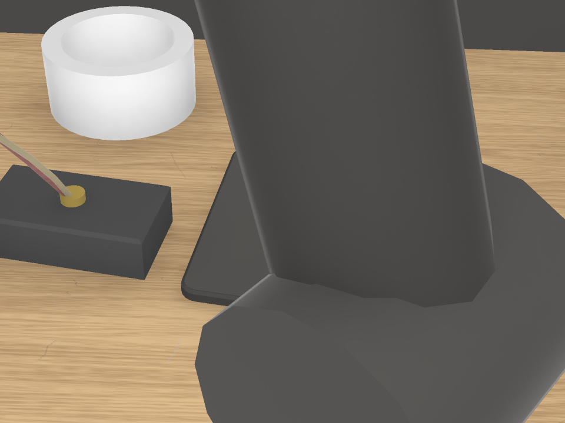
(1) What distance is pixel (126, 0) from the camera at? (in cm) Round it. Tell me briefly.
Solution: Around 223 cm.
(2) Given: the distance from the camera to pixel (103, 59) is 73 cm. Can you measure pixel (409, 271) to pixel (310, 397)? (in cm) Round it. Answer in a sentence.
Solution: I get 5 cm.
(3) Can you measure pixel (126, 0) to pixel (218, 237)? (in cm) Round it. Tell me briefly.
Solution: 195 cm
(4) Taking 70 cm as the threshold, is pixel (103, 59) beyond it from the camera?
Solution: Yes
